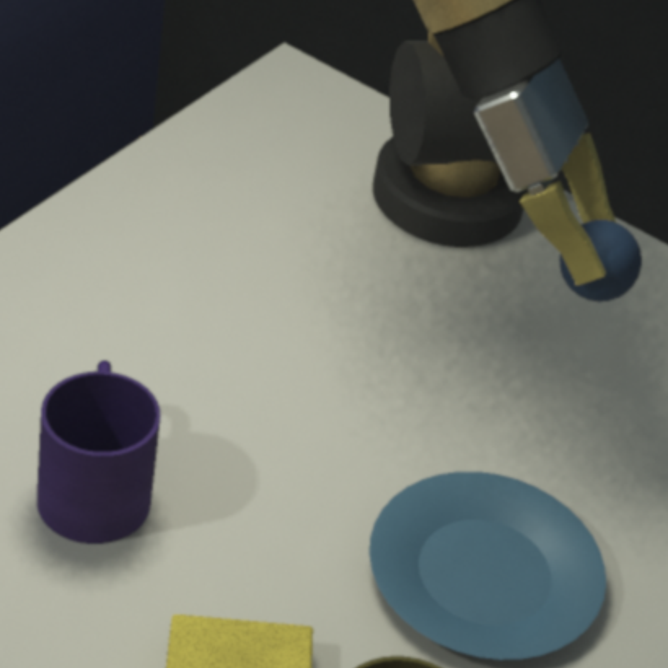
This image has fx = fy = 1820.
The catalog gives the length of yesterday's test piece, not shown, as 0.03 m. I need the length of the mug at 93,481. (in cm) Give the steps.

Depth ≈ 122.1 cm
Endpoints: (90, 543), (105, 360)
Apparent size = √((105 − 90)² + (543 − 360)²) = 184 px
Actual size = depth × apparent size ÷ focal length = 122.1 × 184 ÷ 1820 = 12.3 cm
